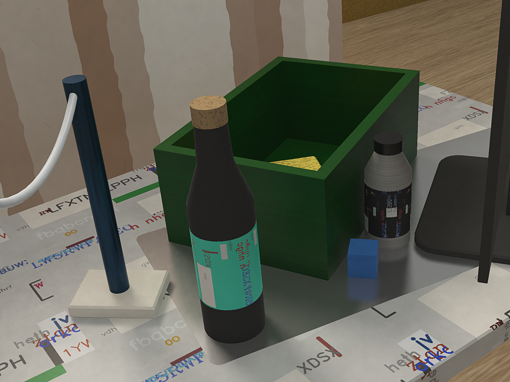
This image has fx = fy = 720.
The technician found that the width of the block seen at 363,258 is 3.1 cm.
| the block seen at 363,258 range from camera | 74.2 cm |
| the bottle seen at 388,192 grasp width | 4.9 cm |
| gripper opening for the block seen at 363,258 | 3.1 cm |
